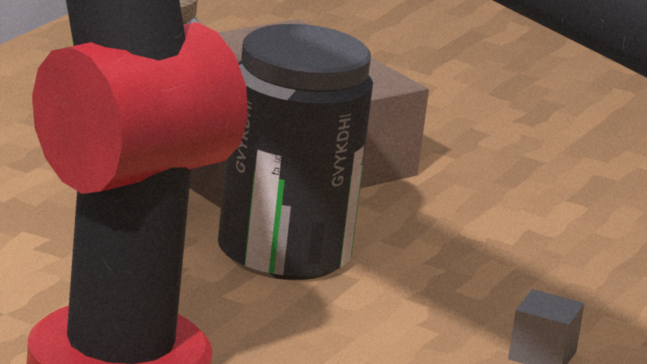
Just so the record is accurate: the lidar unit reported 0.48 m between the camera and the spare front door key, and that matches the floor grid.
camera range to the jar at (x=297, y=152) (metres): 1.44
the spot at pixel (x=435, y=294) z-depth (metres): 1.48
